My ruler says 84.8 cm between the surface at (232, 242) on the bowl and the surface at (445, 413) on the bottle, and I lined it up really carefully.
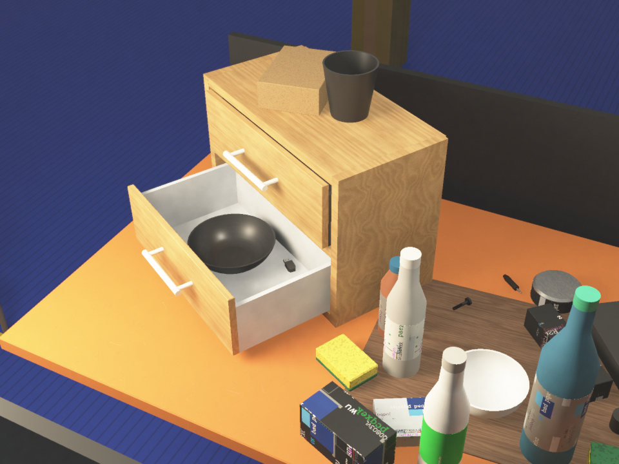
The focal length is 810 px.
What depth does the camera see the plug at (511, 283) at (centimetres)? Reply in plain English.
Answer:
In camera coordinates, the plug at (511, 283) has a depth of 200.5 cm.
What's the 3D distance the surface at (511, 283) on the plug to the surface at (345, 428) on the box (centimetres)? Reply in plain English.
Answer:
Straight-line distance, the surface at (511, 283) on the plug to the surface at (345, 428) on the box: 67.4 cm.
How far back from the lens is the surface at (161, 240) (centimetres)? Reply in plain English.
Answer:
The depth at the surface at (161, 240) is 194.5 cm.
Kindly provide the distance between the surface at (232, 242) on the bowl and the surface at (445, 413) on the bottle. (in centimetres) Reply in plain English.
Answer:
A straight line from the surface at (232, 242) on the bowl to the surface at (445, 413) on the bottle would be 84.8 cm long.
